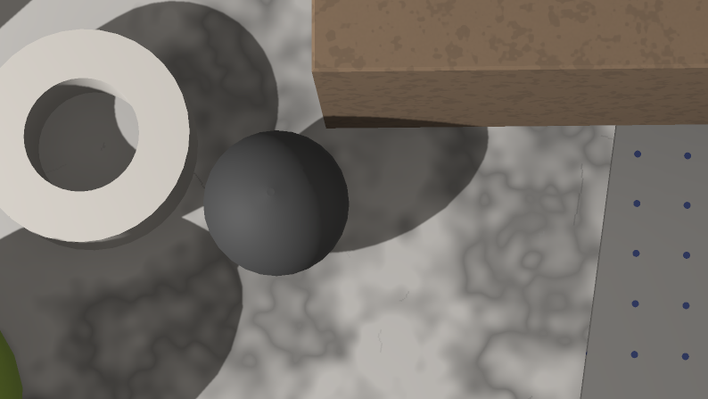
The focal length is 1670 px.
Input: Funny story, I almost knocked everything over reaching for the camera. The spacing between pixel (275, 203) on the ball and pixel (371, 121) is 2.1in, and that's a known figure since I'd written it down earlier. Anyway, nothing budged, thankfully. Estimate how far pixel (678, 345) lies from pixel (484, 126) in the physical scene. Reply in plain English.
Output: Straight line: 3.7in.
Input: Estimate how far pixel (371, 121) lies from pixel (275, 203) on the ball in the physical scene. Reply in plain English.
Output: I get 2.1in.
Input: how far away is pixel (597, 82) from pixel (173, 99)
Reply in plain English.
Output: Straight line: 5.3in.
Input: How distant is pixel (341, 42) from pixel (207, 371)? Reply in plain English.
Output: 5.1in
